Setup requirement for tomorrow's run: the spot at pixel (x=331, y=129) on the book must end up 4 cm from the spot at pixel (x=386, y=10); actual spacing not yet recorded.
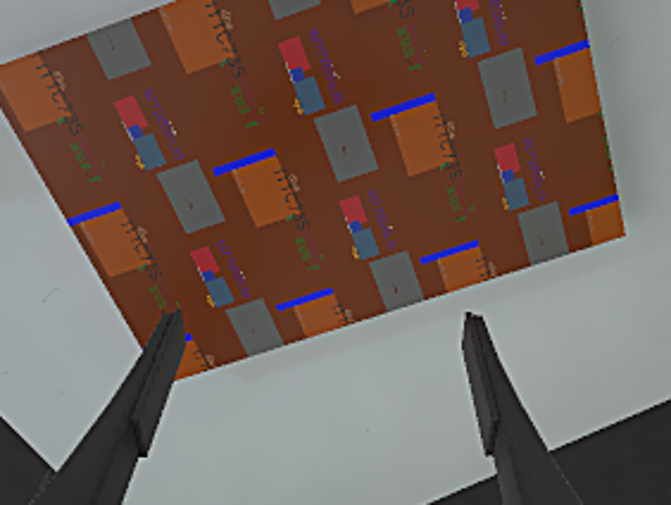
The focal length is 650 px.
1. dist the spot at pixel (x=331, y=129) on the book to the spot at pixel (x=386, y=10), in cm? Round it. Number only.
5
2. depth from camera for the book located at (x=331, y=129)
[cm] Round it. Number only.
25
